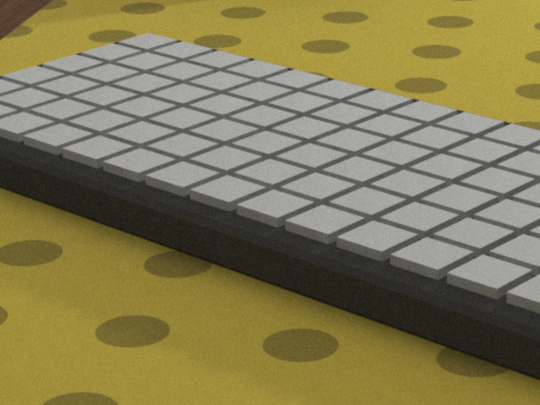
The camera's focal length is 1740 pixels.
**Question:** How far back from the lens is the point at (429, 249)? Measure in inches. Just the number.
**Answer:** 18.6

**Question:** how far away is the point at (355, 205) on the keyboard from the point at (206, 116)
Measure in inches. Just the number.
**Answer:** 3.7

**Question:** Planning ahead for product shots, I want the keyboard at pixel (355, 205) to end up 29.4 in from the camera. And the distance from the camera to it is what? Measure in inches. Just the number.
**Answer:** 19.8

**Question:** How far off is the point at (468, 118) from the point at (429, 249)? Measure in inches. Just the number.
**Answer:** 4.4

